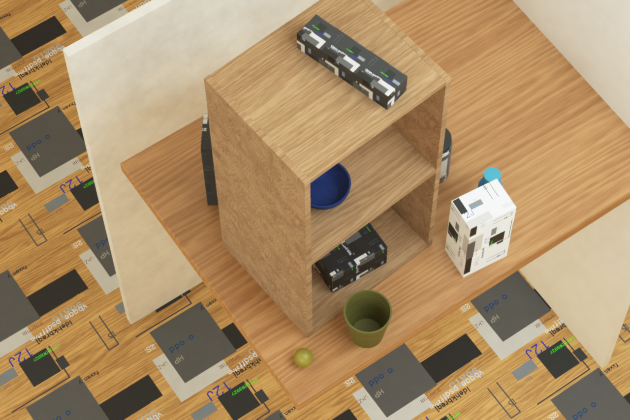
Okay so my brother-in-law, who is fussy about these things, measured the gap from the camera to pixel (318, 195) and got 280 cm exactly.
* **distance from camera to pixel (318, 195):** 280 cm.
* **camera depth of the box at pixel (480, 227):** 290 cm.
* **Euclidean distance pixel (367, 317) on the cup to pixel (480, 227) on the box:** 26 cm.
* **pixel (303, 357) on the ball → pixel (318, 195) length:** 31 cm.
